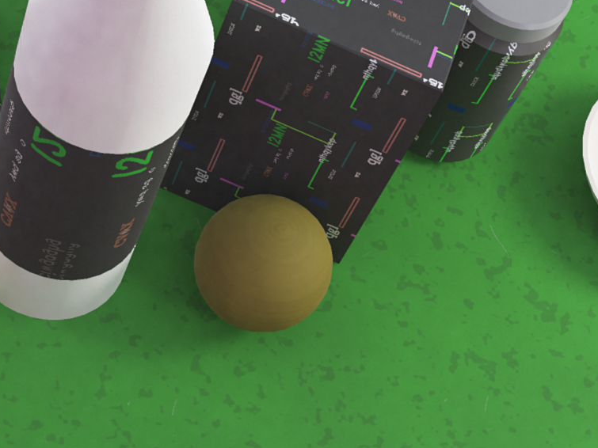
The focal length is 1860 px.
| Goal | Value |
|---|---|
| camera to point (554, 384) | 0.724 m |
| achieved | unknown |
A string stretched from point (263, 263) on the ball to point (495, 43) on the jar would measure 0.161 m.
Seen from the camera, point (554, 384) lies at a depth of 0.95 m.
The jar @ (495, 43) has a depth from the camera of 0.909 m.
